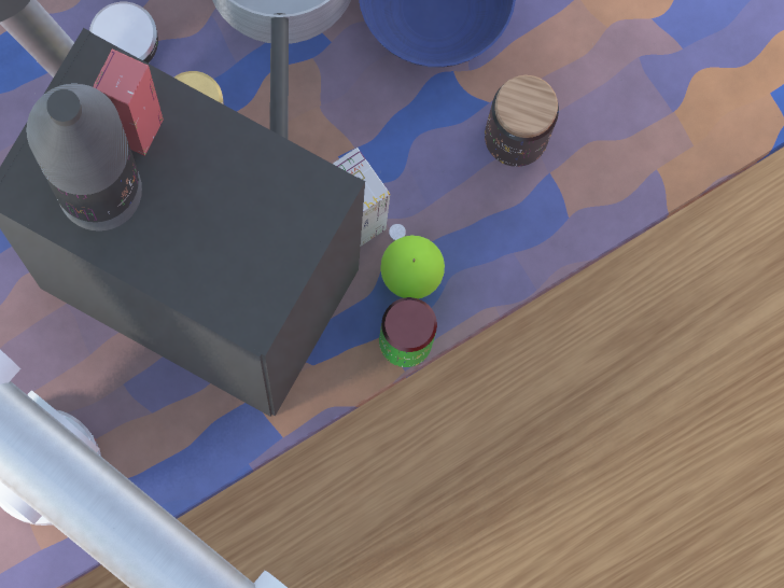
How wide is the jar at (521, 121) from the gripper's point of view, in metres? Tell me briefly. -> 0.08m, roughly.
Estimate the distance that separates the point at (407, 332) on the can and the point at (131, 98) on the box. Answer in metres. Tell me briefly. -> 0.6m or so.
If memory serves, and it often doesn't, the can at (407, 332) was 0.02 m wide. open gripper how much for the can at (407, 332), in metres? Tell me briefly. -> Approximately 0.06m.
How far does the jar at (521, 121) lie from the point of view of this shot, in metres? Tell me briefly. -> Estimated at 2.53m.
